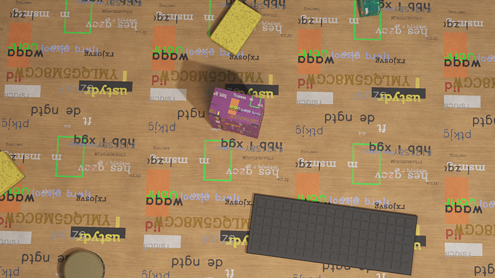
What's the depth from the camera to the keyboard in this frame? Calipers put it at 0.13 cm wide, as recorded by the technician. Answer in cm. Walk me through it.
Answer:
0.13 cm can't be right, so I'll go by the picture.
True size ≈ 12.9 cm
Edges: (328, 264), (336, 205)
Size in pixels = √((336 − 328)² + (264 − 205)²) = 60 px
Focal length ≈ 890 px
Distance from the camera = focal length × true size / size in pixels = 890 × 12.9 / 60 = 191.3 cm
